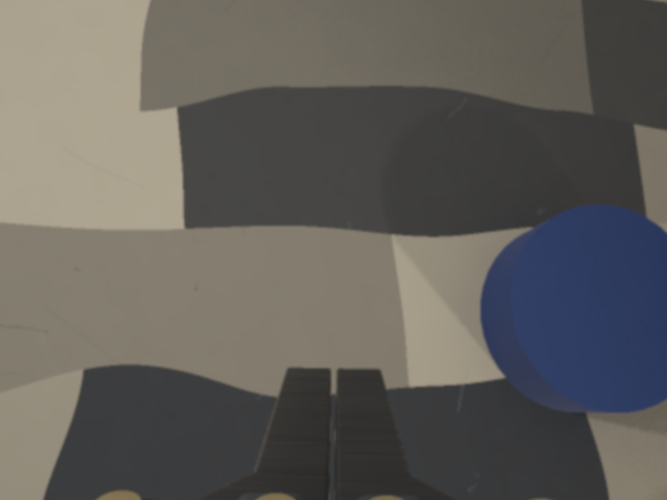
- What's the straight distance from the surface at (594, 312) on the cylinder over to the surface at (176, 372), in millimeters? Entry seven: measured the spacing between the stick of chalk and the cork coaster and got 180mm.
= 106
